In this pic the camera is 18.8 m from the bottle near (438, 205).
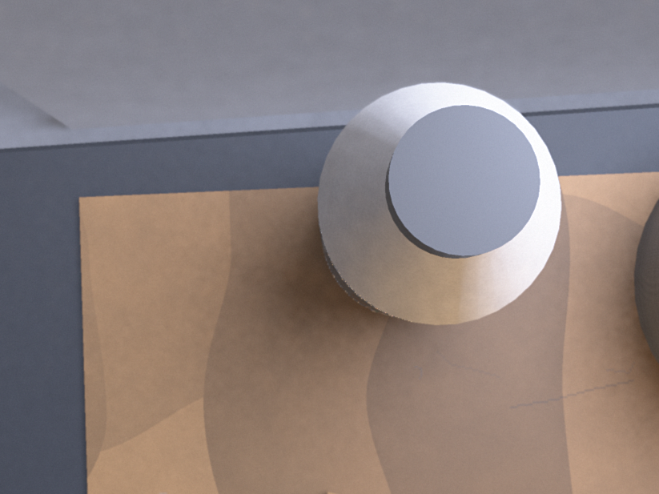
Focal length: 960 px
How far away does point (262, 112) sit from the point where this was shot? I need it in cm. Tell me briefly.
About 122.5 centimeters.

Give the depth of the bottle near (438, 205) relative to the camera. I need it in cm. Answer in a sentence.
18.8 m can't be right. It looks like about 18.8 centimeters.

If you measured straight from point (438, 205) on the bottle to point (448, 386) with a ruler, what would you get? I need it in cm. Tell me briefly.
About 15.4 centimeters.

